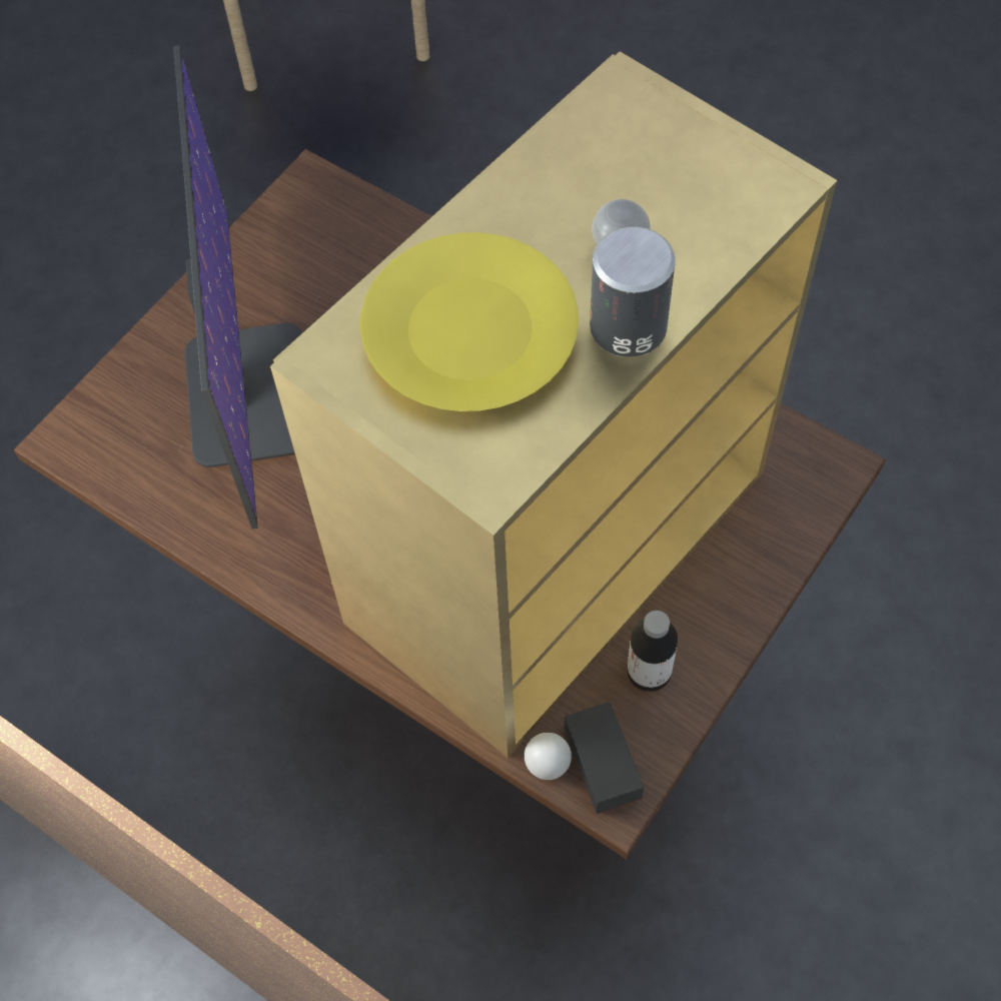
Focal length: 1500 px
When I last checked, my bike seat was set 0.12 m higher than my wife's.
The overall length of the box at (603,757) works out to 0.12 m.
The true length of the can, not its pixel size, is 0.12 m.
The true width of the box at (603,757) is 0.06 m.
